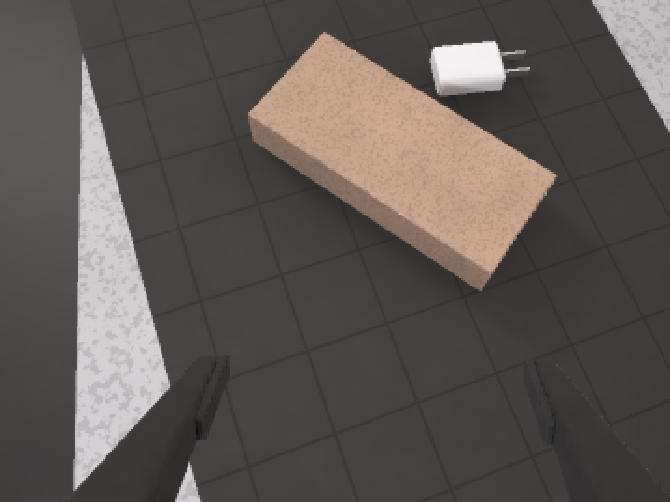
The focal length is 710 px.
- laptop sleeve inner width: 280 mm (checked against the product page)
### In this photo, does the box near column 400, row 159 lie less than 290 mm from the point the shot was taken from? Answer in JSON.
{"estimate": false}

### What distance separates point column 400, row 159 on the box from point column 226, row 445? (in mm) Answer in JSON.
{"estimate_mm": 176}

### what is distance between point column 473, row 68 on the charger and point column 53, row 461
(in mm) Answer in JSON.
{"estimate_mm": 841}

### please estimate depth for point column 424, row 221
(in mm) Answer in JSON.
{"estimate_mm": 377}

